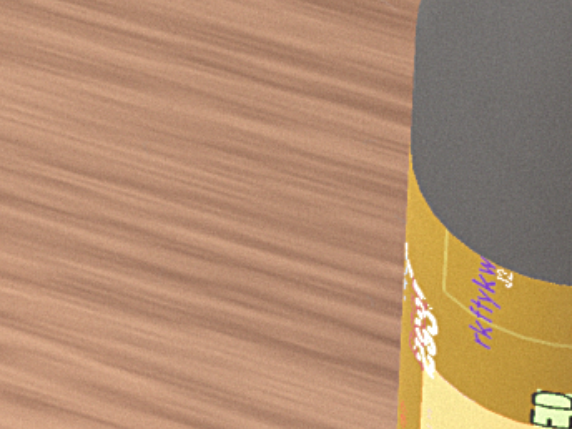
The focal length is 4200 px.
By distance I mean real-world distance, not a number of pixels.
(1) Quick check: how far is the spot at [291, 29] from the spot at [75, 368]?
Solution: 0.128 m.
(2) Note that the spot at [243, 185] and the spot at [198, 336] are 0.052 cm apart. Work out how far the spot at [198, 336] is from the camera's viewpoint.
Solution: 1.051 m.
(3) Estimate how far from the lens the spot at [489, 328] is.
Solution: 0.886 m.
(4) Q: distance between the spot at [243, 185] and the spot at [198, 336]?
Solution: About 0.052 m, going by the photo. Is 0.052 cm a typo?
